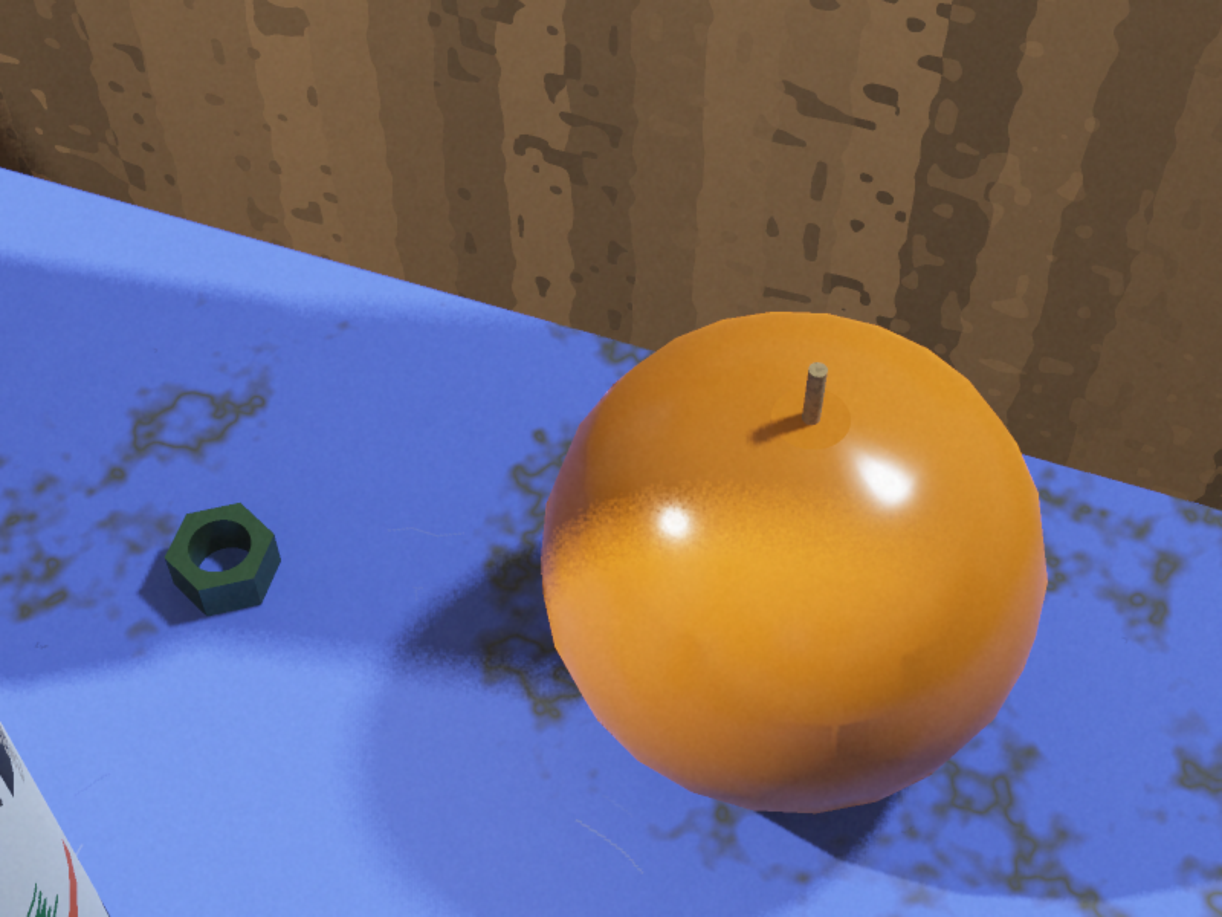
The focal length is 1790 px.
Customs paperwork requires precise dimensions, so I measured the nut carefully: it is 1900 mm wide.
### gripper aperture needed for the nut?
It looks closer to 18 mm, so I'd double-check that 1900 mm.

